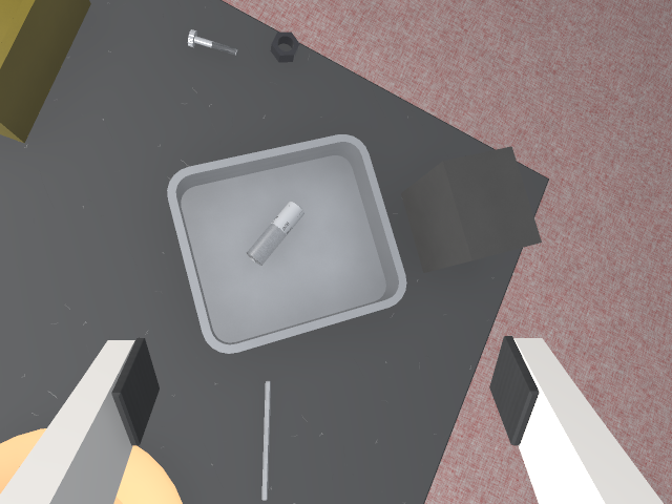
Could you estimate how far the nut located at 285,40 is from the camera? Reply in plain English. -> The distance between the lens and the nut located at 285,40 is 369 mm.
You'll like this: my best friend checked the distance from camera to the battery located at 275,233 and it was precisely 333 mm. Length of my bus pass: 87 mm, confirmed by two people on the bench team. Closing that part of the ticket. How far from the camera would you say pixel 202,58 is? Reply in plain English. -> The distance between the lens and pixel 202,58 is 358 mm.
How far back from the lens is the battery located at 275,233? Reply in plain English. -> In camera coordinates, the battery located at 275,233 has a depth of 333 mm.
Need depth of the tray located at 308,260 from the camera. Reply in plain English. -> The distance from the camera to the tray located at 308,260 is 350 mm.
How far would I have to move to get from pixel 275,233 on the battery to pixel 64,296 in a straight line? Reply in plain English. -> The 3D distance between pixel 275,233 on the battery and pixel 64,296 comes to 150 mm.
